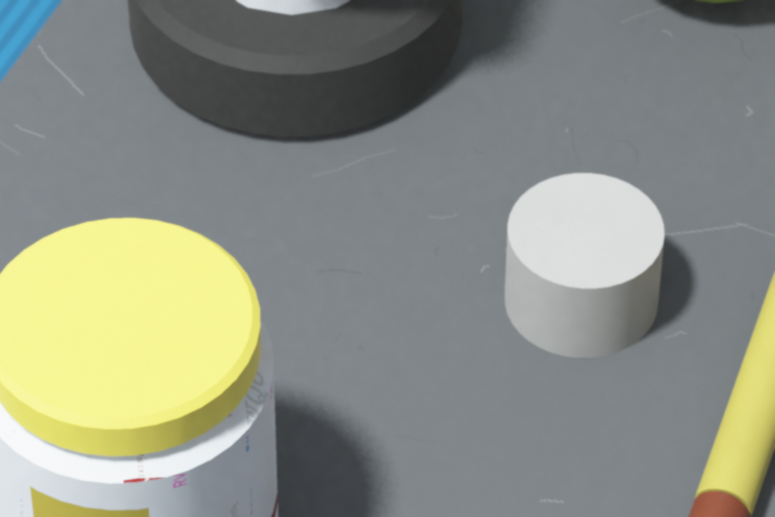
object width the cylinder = 45 mm
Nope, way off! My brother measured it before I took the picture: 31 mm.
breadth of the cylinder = 31 mm
